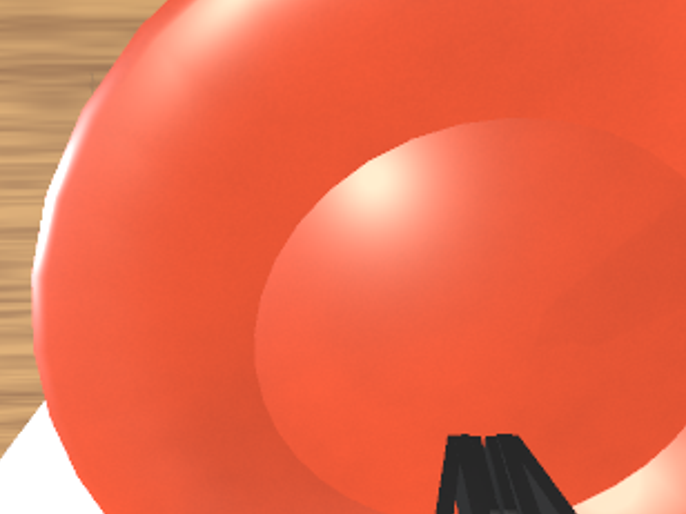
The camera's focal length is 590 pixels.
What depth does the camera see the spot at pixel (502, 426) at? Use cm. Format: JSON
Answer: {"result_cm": 15.1}
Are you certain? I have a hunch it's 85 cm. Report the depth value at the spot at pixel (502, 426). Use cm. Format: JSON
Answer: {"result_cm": 15.1}
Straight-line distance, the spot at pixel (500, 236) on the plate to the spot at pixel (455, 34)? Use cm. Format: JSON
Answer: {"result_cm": 4.5}
